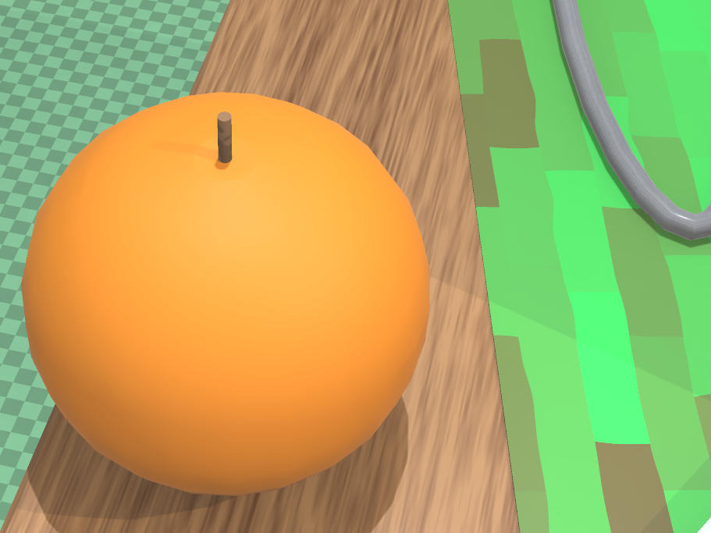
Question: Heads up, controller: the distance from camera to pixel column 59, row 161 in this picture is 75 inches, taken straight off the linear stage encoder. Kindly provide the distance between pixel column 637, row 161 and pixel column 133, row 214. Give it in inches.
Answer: 7.4

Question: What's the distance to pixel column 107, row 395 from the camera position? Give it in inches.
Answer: 13

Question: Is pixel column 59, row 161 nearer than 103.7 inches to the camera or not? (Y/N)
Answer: Y

